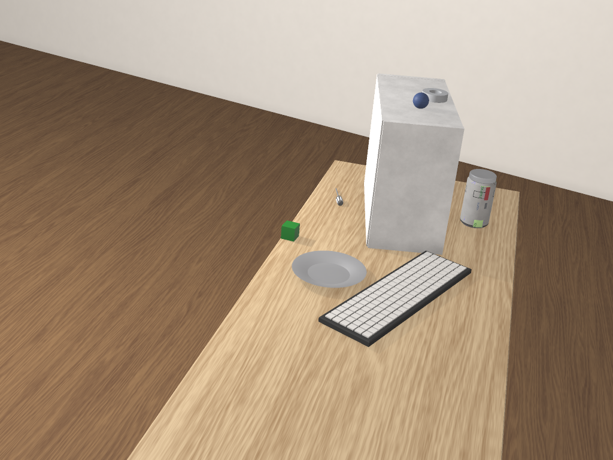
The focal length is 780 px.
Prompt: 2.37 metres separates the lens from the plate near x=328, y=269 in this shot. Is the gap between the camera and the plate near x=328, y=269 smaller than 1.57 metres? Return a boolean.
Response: False

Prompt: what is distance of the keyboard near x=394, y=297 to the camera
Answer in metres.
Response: The depth of the keyboard near x=394, y=297 is 2.22 metres.

